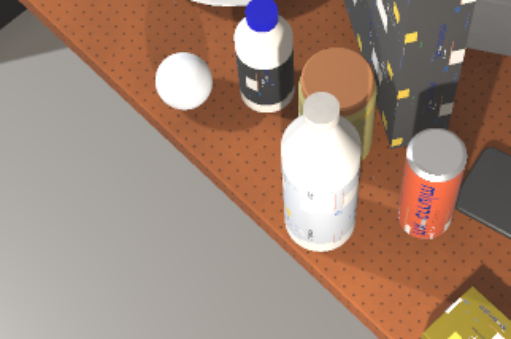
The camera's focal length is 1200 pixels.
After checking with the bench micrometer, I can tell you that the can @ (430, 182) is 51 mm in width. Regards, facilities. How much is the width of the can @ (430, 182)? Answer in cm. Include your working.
True size: about 5.1 cm (your figure)
No estimate is needed, so the answer is 5.1 cm.
